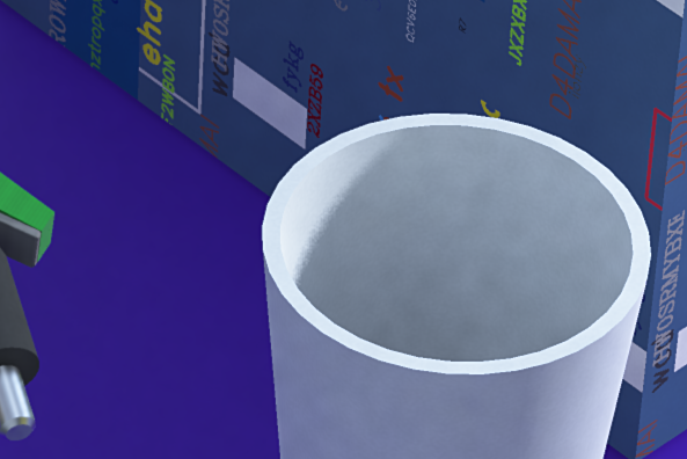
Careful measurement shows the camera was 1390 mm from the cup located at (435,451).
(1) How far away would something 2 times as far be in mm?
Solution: 2780 mm
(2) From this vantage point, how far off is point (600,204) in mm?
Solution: about 1423 mm
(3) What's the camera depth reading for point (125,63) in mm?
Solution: about 1630 mm
